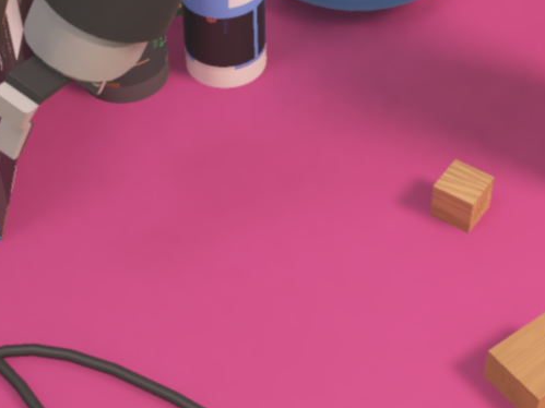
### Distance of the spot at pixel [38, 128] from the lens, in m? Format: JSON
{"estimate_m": 0.781}

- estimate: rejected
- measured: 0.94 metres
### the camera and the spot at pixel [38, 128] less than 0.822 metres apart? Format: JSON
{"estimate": false}

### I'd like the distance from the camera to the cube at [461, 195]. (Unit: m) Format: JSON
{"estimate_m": 0.846}

